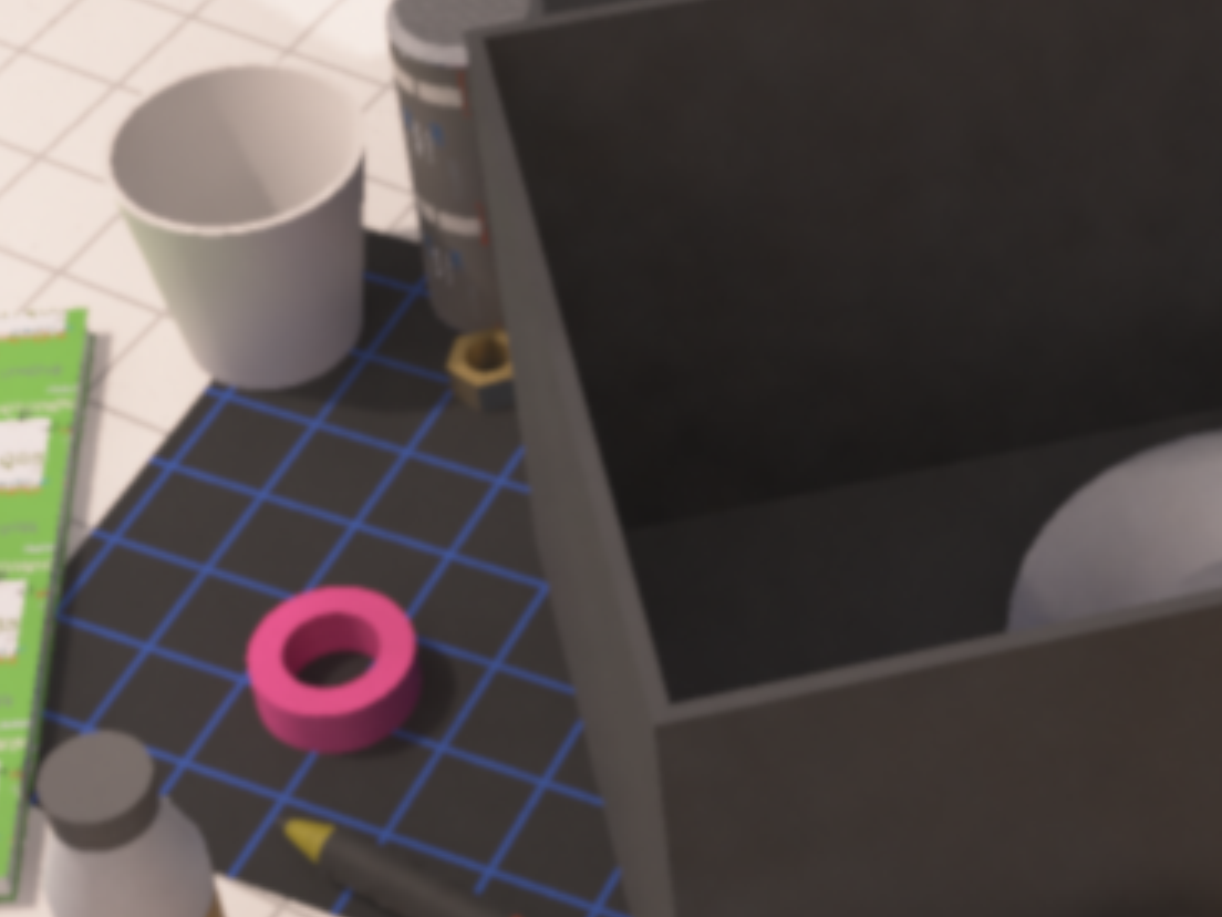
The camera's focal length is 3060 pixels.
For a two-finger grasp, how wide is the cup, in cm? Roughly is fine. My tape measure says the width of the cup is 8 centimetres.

8 centimetres, going by the figure you gave.

